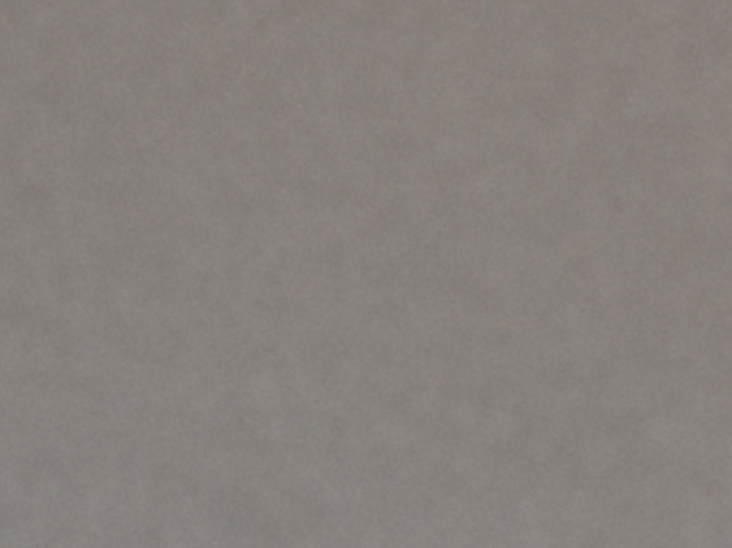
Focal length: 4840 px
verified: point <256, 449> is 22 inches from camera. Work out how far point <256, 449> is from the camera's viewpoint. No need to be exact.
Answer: 22 inches.
